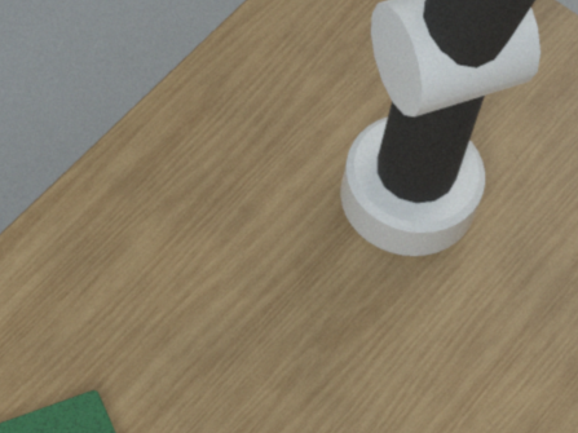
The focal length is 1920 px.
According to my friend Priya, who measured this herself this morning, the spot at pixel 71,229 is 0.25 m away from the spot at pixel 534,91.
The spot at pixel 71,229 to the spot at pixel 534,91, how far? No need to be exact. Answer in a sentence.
The segment joining the spot at pixel 71,229 and the spot at pixel 534,91 has a length of 0.25 m.

